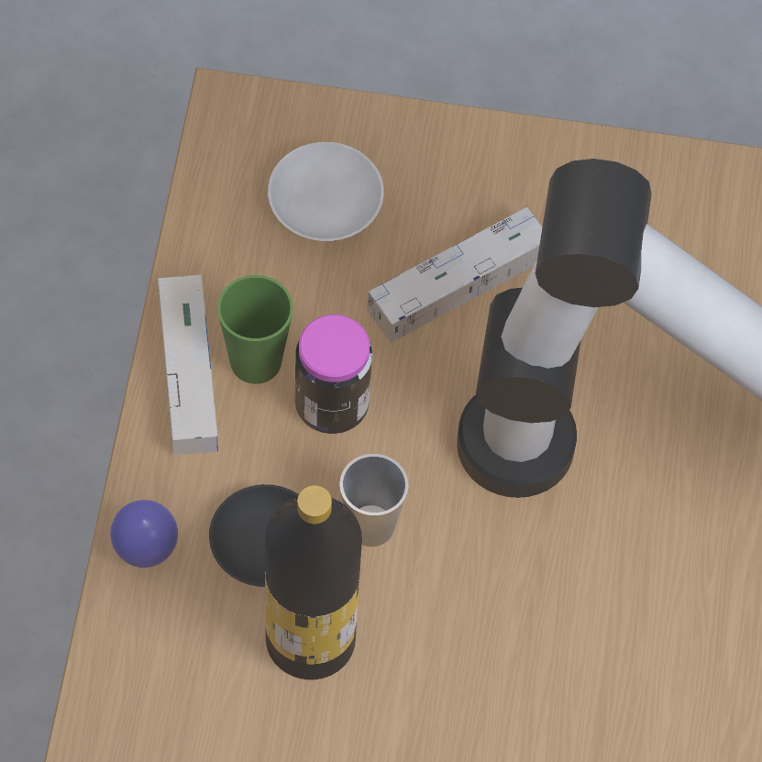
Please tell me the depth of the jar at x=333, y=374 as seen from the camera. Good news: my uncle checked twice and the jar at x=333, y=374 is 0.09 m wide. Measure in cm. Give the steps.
Physical size ≈ 9.0 cm (your figure)
Edges: (295, 374), (370, 374)
Apparent size = 370 − 295 = 75 px
Focal length ≈ 2970 px
Distance = focal length × physical size / apparent size = 2970 × 9.0 / 75 = 356.4 cm
